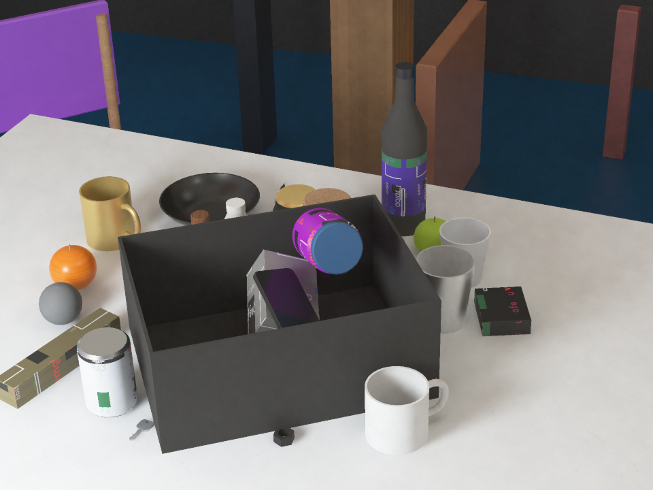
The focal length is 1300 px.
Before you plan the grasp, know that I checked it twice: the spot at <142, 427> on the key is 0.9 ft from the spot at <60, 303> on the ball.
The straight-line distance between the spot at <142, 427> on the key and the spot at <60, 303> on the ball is 0.9 ft.
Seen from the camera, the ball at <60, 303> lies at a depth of 6.3 ft.
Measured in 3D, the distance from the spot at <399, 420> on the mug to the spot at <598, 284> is 1.7 ft.
